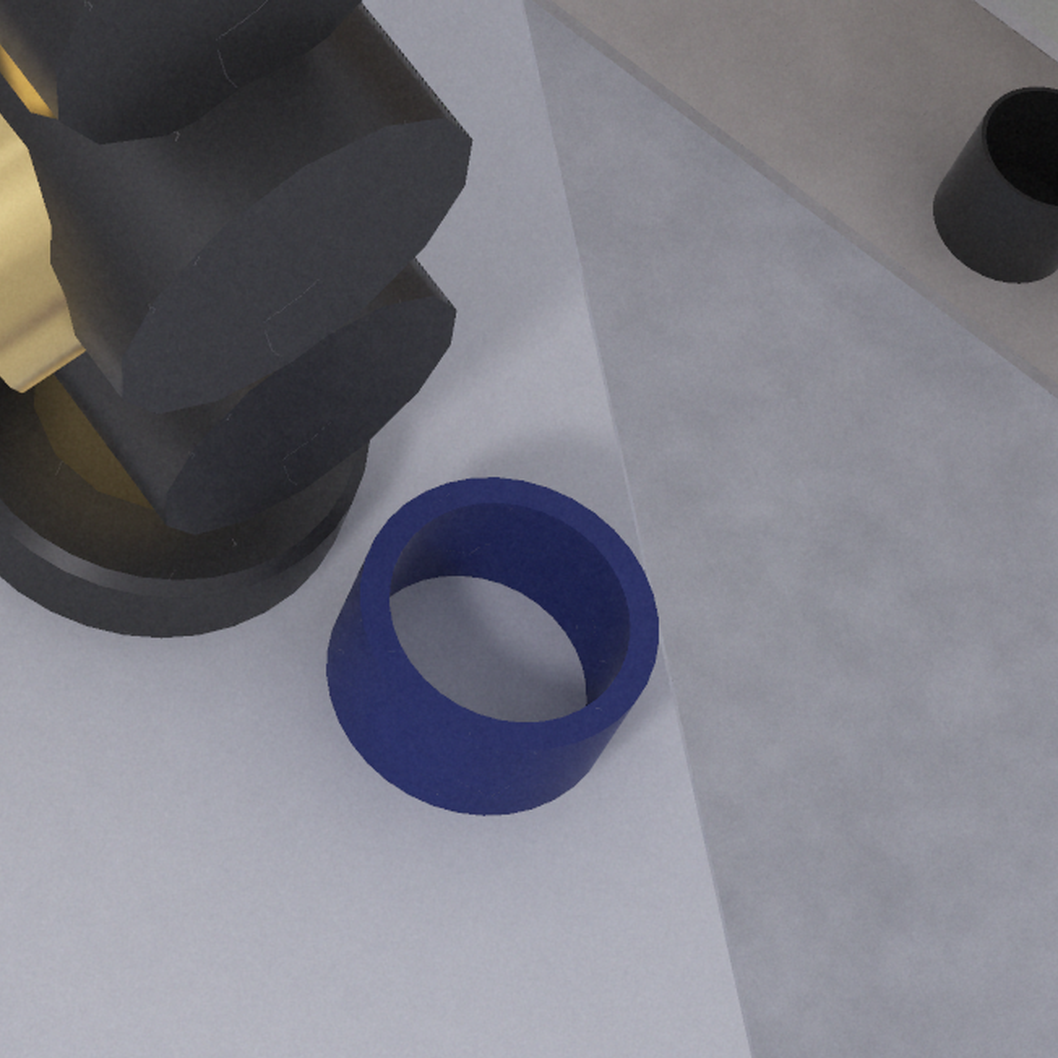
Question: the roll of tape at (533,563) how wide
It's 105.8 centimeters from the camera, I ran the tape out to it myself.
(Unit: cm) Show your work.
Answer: Depth = 105.8 cm, as given
Edge pixels: (356, 579), (627, 715)
Span in the image = sqrt((627 - 356)**2 + (715 - 579)**2) = 303 px
Focal length ~ 3480 px
Physical span = depth * span in the image / focal length = 105.8 * 303 / 3480 = 9.2 cm
